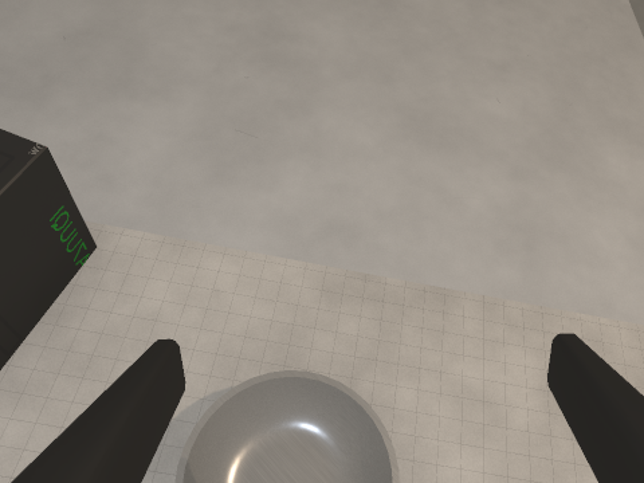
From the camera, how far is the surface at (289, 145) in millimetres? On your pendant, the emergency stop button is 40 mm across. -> Its depth is about 346 mm.
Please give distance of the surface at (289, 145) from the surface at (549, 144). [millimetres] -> It's about 183 mm.
